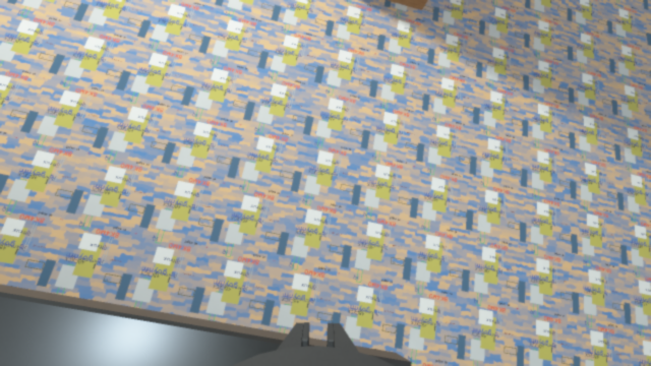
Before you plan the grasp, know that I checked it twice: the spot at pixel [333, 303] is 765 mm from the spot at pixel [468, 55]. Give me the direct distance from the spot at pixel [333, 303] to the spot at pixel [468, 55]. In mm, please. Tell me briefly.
You said it's 765 mm.
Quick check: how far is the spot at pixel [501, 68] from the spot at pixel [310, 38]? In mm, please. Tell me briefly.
Straight line: 548 mm.
